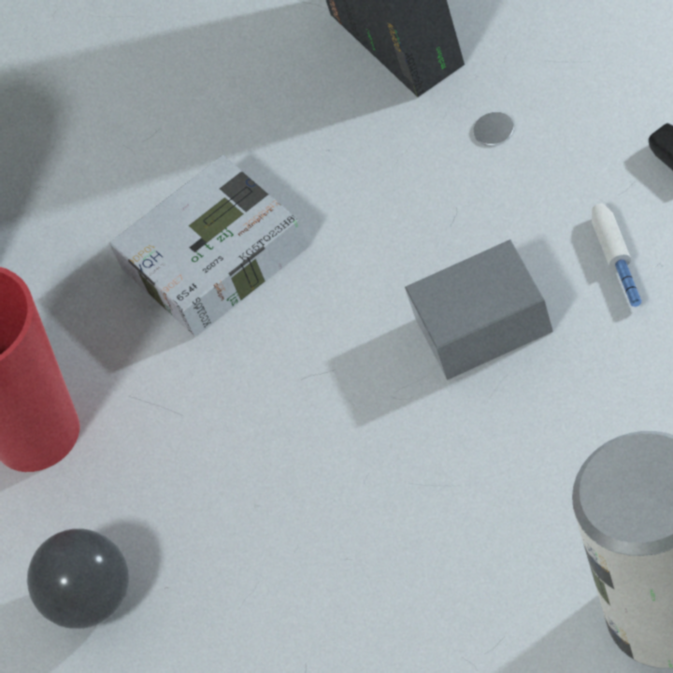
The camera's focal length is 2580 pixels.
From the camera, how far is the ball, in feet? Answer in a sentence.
The depth is 4.2 feet.
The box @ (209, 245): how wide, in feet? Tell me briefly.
Something like 0.3 feet.
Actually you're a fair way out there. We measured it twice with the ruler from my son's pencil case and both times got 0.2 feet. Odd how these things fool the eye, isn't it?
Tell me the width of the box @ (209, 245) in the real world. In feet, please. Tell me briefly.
0.2 feet
